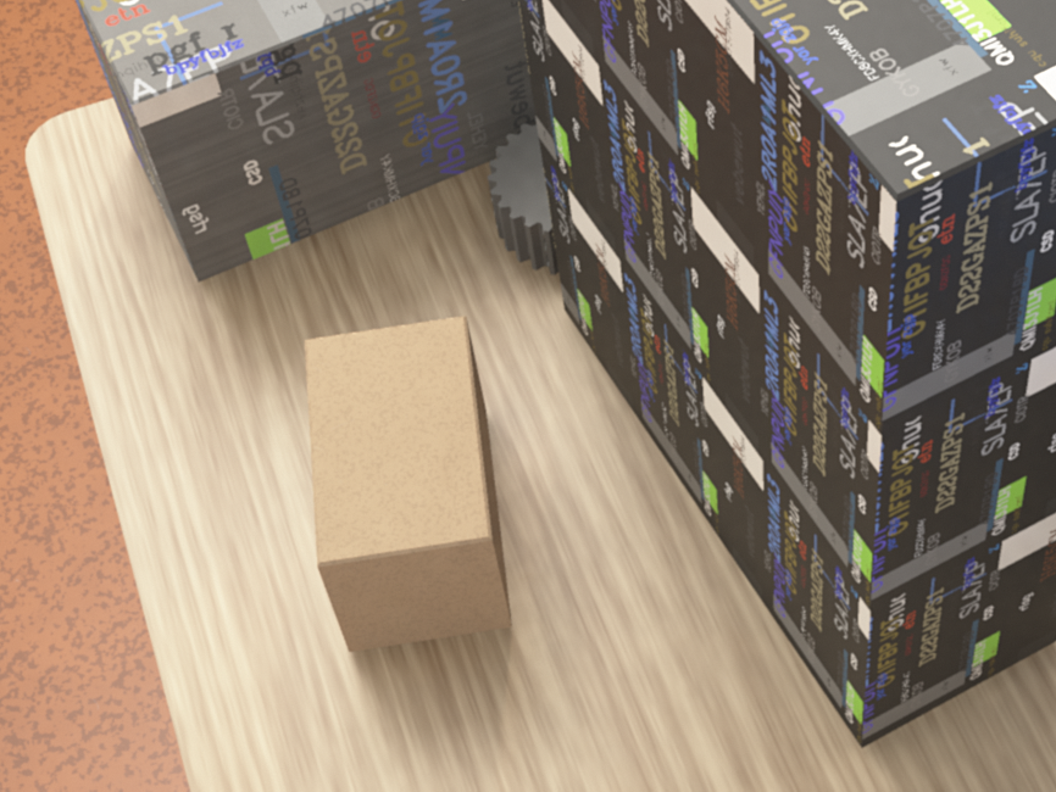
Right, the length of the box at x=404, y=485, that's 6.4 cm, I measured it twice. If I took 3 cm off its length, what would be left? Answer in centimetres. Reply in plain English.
It works out to 3.4 cm.
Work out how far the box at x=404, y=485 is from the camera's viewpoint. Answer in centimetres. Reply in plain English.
The depth is 39.9 cm.
